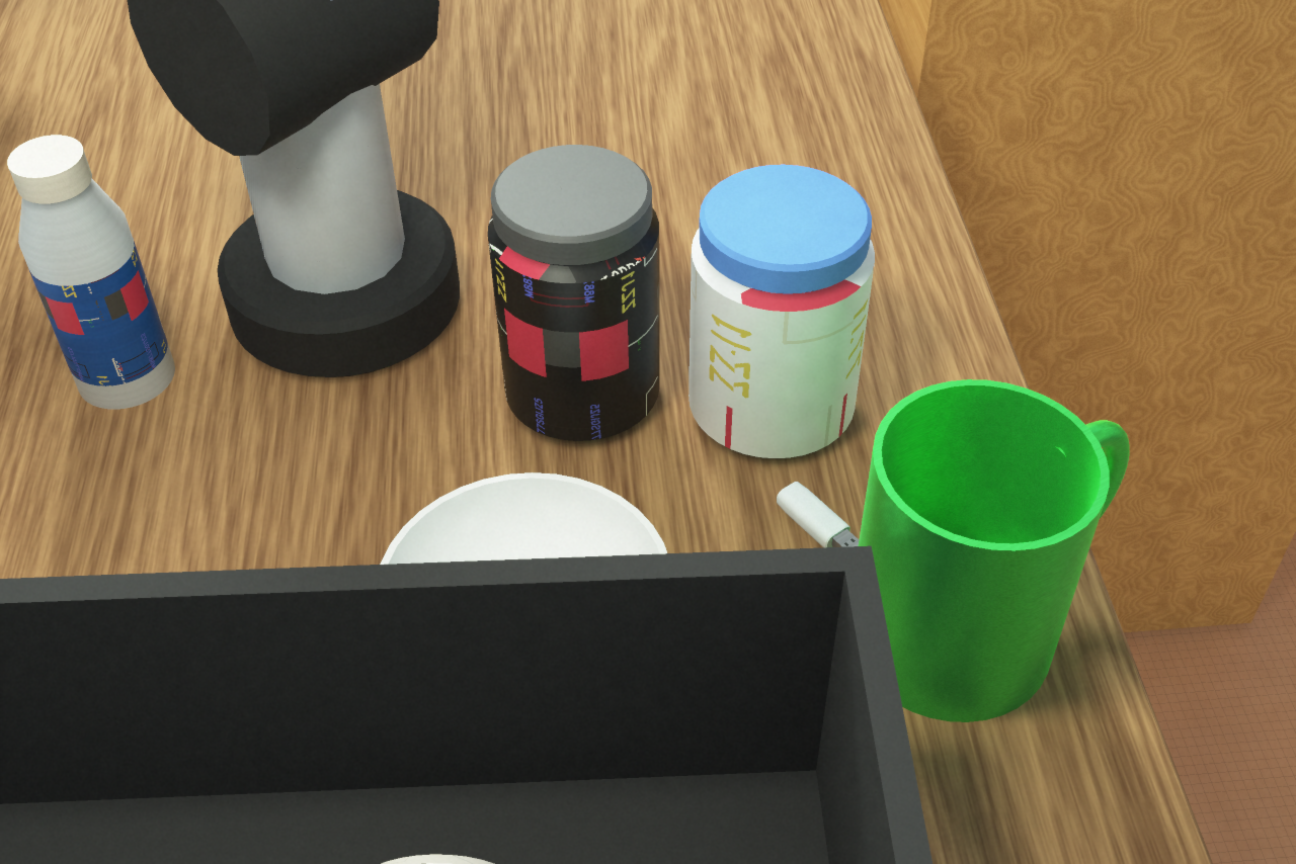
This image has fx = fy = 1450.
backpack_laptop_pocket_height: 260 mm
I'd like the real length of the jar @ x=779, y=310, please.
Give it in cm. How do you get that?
Depth ~ 61.8 cm
Edges: (779, 458), (784, 165)
Size in pixels = sqrt((784 - 779)**2 + (458 - 165)**2) = 293 px
Real size = depth * size in pixels / focal length = 61.8 * 293 / 1450 = 12.5 cm
